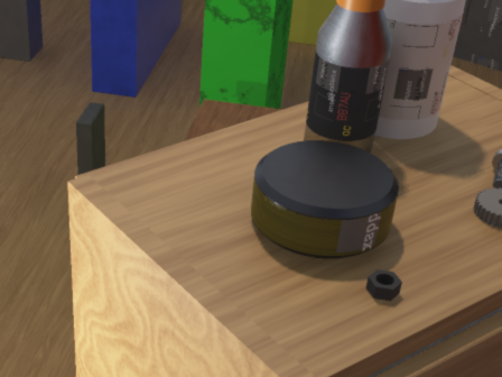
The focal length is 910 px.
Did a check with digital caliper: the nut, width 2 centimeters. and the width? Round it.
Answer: 2 centimeters.
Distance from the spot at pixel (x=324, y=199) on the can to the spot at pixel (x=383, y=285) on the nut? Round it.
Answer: 6 centimeters.
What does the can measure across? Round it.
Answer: 9 centimeters.
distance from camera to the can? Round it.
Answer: 56 centimeters.
